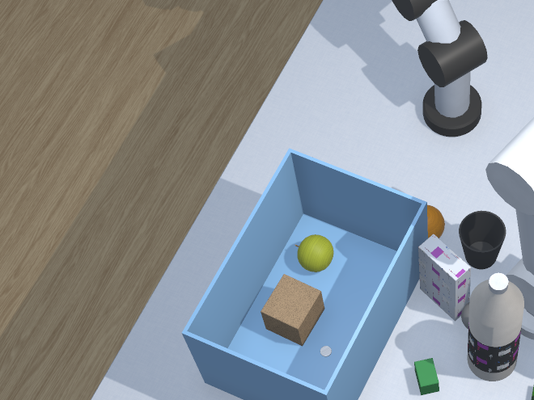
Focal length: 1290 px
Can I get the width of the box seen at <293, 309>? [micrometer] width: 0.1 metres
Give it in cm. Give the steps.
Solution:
Actual span = 10.0 cm (given)
Answer: 10.0 cm
